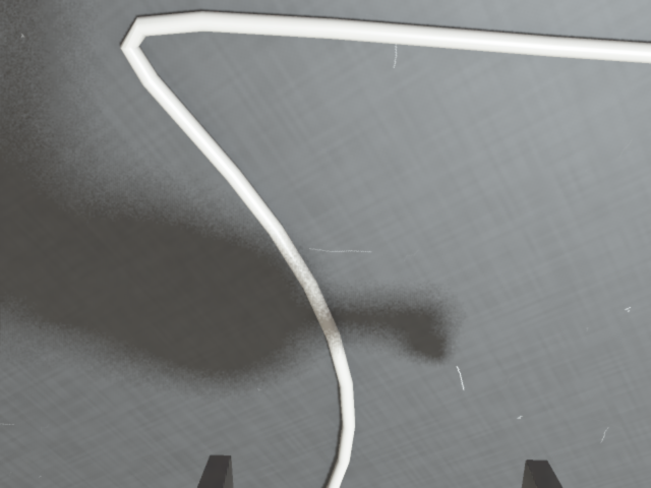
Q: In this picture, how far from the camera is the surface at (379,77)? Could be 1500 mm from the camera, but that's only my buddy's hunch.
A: 145 mm
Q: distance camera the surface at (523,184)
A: 158 mm
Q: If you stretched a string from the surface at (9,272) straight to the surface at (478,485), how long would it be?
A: 182 mm
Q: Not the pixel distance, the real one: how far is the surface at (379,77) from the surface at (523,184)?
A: 49 mm
